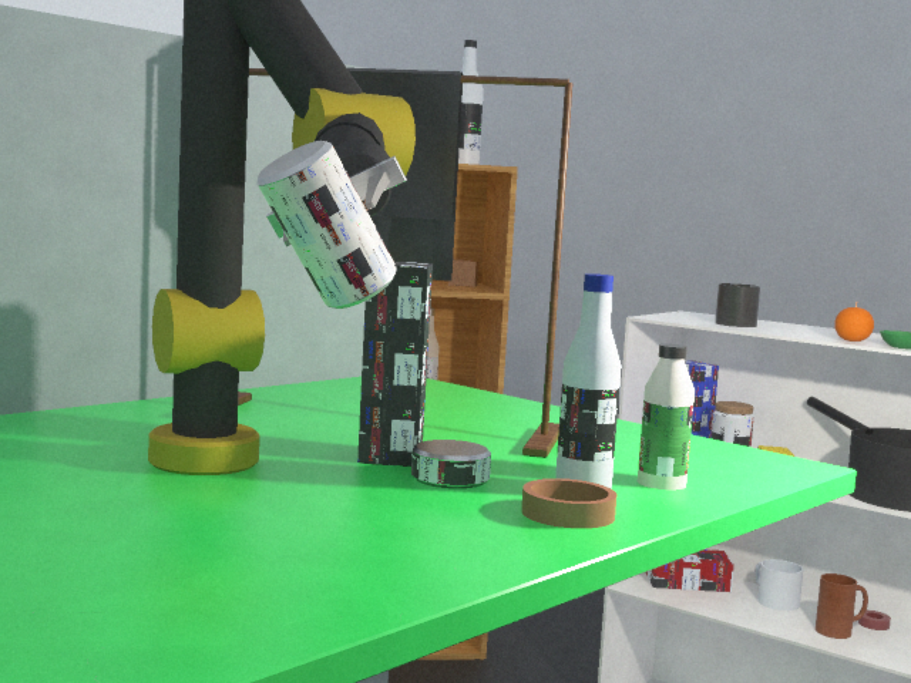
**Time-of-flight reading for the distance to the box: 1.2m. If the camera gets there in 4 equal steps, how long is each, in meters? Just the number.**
0.3

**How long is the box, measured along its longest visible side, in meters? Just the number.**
0.225

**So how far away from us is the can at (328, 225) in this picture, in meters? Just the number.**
0.835

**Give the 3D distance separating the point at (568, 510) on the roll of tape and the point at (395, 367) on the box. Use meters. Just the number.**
0.282

